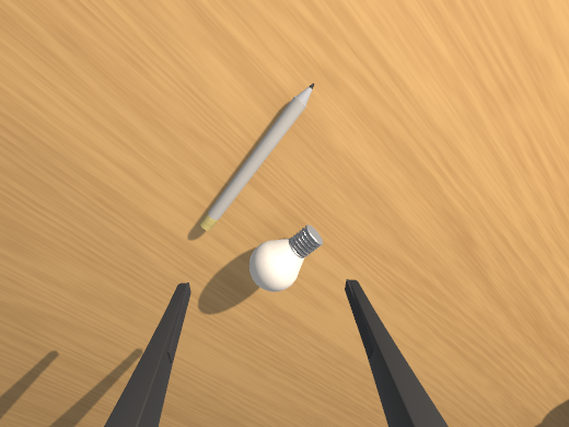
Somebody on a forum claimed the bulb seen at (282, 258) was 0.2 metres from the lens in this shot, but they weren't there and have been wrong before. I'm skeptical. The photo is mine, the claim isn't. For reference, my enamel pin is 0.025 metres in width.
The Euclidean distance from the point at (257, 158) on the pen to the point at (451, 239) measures 0.159 metres.
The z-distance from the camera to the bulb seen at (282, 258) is 0.188 metres.
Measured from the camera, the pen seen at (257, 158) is 0.171 metres away.
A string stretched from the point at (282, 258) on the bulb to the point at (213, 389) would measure 0.215 metres.
